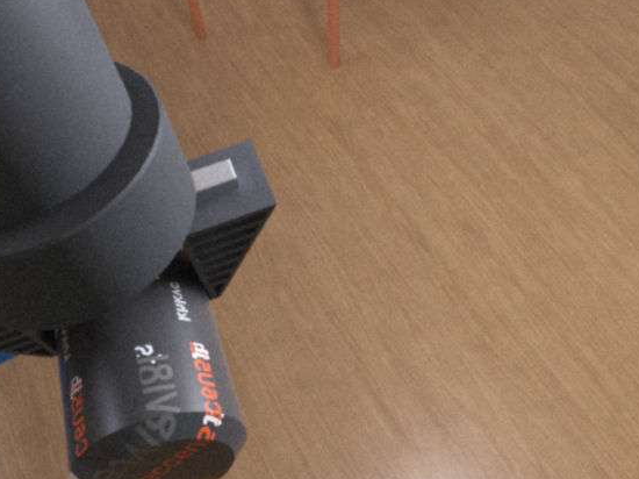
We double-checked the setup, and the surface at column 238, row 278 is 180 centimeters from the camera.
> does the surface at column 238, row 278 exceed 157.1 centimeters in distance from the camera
Yes
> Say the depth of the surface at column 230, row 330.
Around 172.6 centimeters
